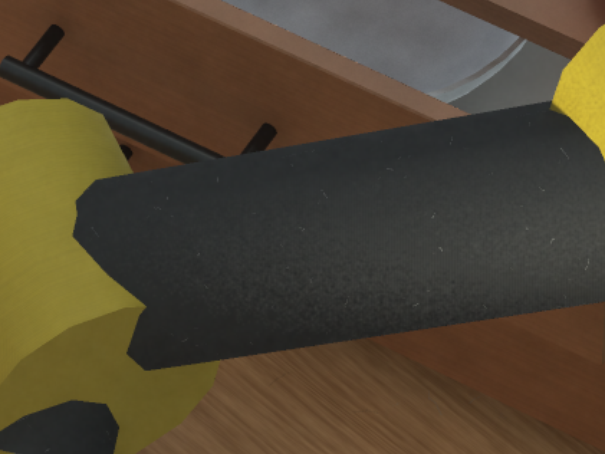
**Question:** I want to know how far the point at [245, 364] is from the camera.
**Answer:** The camera is 255 centimeters from the point at [245, 364].

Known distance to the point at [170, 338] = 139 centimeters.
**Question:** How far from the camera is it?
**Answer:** Depth: 139 centimeters.

